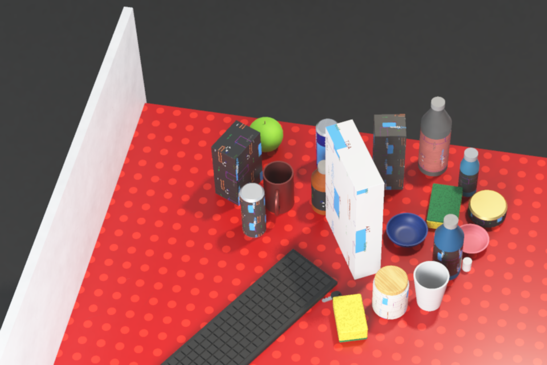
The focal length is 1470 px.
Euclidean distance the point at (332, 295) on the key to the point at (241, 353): 24 centimeters.
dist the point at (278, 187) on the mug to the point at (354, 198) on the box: 29 centimeters.
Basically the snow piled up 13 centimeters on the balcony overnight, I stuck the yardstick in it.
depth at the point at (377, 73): 446 centimeters.
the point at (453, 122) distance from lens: 433 centimeters.
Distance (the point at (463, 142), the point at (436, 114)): 110 centimeters.
